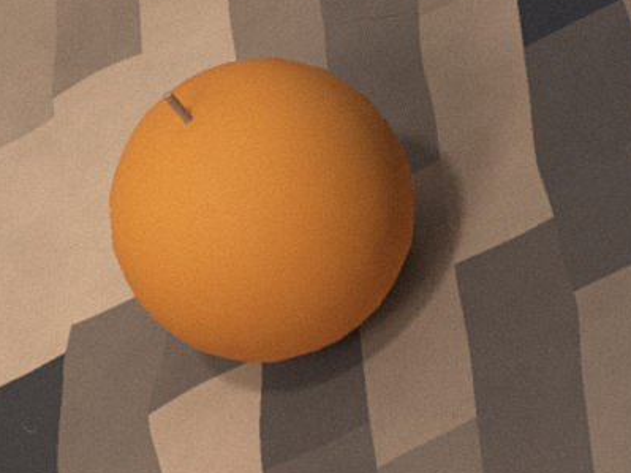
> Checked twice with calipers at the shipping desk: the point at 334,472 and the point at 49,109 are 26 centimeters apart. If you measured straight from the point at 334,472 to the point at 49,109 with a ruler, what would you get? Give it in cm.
26 cm
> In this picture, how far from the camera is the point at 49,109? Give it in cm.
148.7 cm
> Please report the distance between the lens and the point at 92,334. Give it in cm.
138.9 cm
